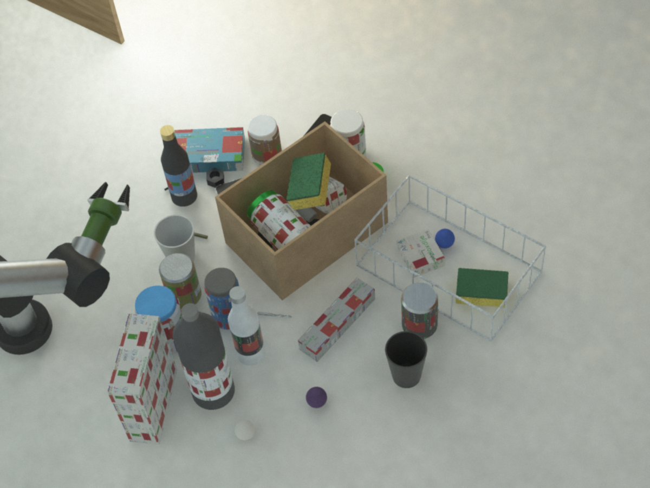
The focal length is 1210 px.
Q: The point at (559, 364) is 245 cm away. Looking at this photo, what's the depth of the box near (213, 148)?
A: 278 cm
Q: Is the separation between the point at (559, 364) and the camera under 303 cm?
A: yes
